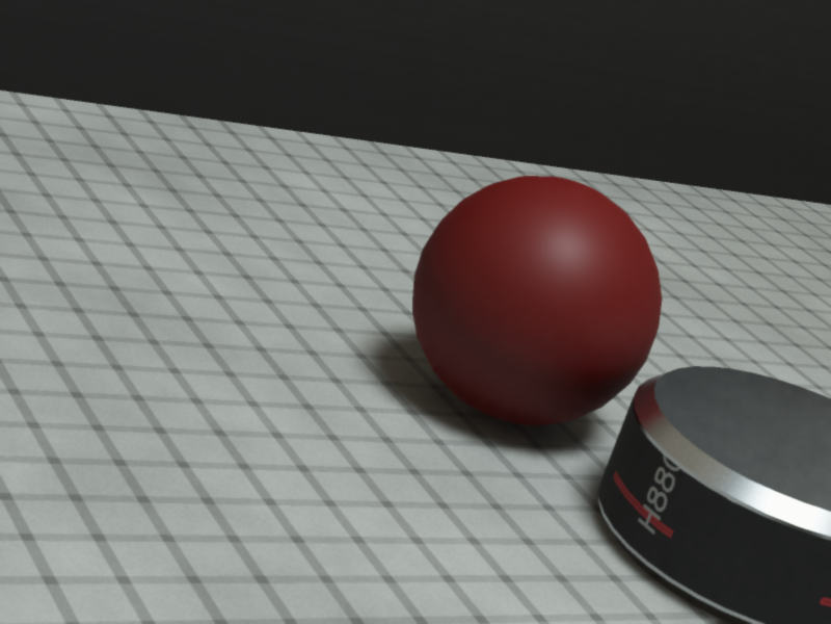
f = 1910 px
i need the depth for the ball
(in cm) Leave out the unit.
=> 47.8
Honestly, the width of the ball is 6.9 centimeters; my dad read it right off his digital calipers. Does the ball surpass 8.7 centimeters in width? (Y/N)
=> N.
